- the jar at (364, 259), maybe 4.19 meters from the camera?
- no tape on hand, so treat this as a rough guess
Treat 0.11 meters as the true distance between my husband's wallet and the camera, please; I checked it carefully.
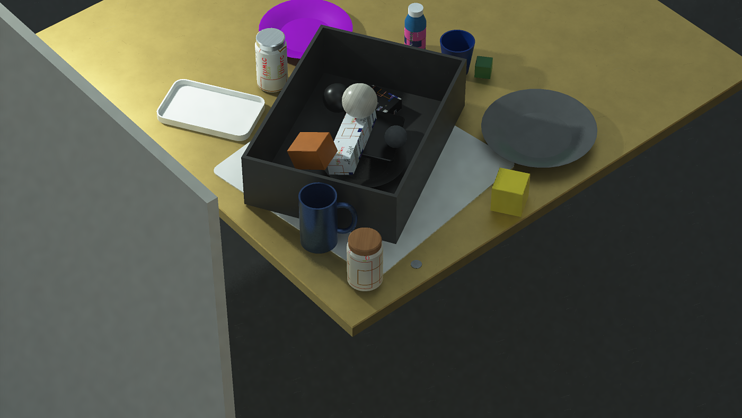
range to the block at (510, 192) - 3.51 meters.
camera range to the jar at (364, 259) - 3.35 meters.
